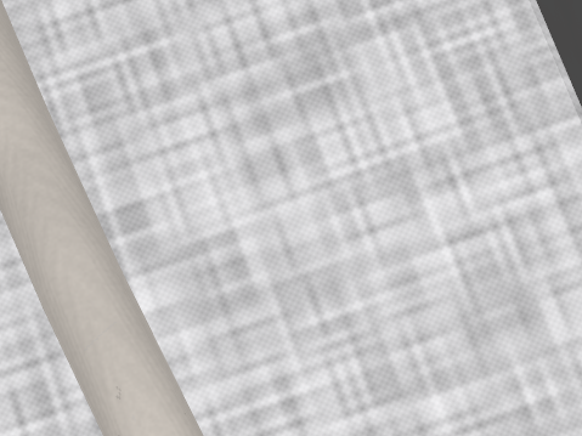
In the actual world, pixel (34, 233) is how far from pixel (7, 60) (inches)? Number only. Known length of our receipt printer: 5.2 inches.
1.2
